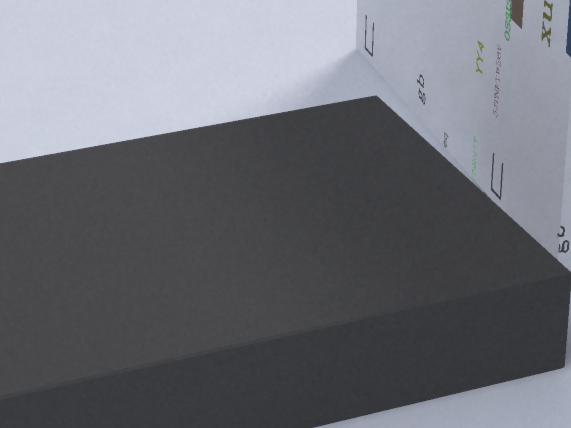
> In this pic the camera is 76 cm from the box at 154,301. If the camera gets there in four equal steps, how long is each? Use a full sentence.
Going by the figure you gave, it's 19 cm.
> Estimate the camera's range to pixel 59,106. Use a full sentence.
Seen from the camera, pixel 59,106 lies at a depth of 96.9 cm.
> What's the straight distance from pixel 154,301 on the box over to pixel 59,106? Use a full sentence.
A straight line from pixel 154,301 on the box to pixel 59,106 would be 22.6 cm long.
